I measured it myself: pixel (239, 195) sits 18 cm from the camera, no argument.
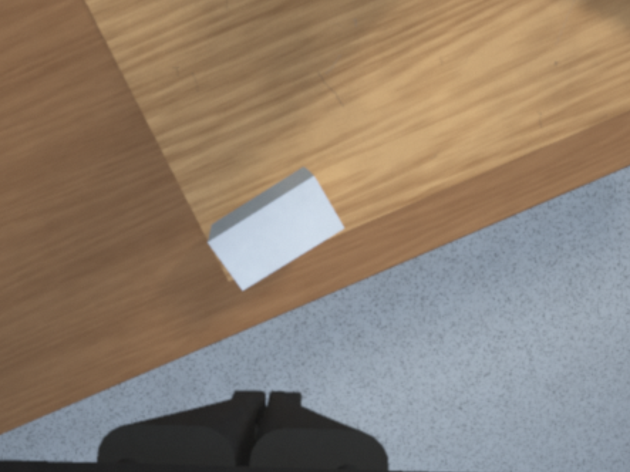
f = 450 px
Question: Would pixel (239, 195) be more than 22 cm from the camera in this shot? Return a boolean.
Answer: false

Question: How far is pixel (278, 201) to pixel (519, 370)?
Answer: 95.6 cm

